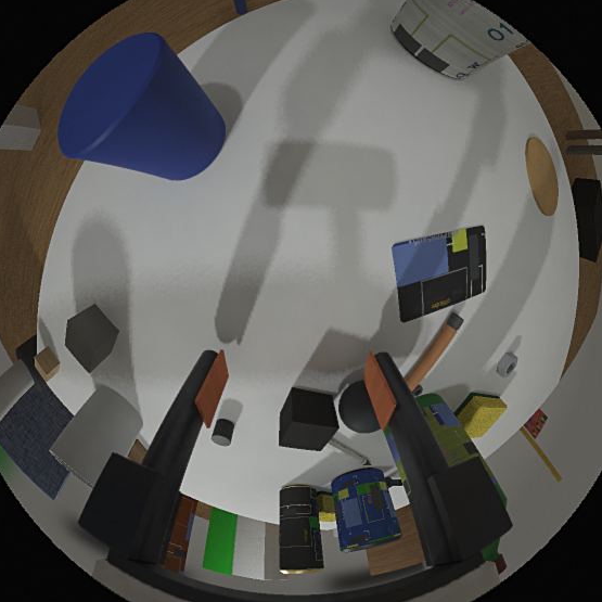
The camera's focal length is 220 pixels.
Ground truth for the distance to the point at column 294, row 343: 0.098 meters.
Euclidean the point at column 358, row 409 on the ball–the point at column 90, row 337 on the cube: 0.138 meters
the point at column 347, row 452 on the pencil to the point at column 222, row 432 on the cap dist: 0.09 meters
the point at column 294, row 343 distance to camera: 0.098 meters
